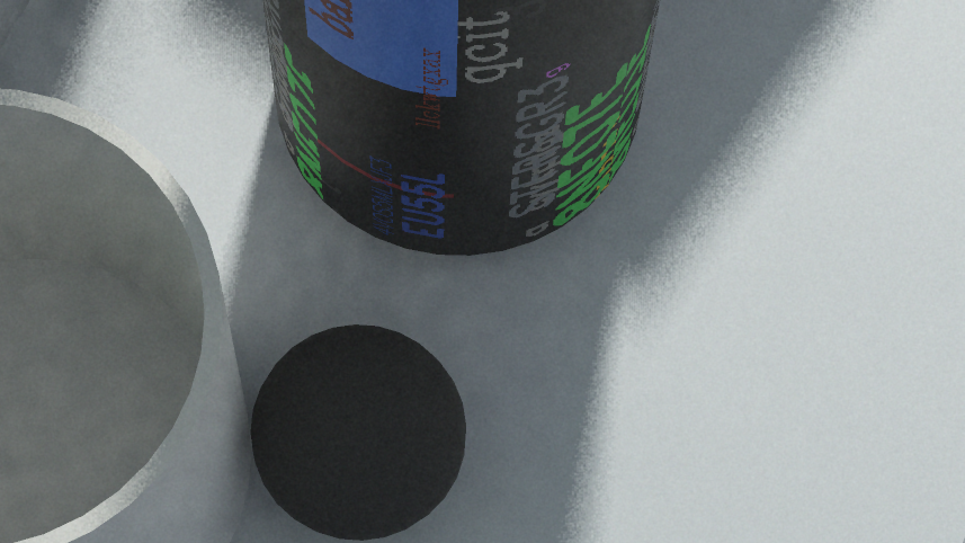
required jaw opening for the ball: 39 mm
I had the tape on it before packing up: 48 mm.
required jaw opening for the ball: 48 mm
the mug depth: 630 mm
